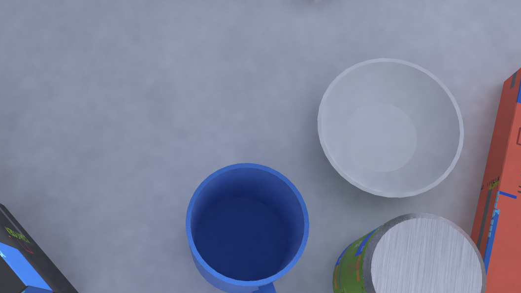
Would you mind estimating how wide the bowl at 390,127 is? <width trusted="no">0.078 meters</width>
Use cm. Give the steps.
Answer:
Distance from the camera ≈ 49.4 cm
Endpoints: (317, 127), (463, 127)
Size in the image = 463 - 317 = 146 px
Focal length ≈ 650 px
Physical size = distance from the camera · size in the image / focal length = 49.4 · 146 / 650 = 11.1 cm
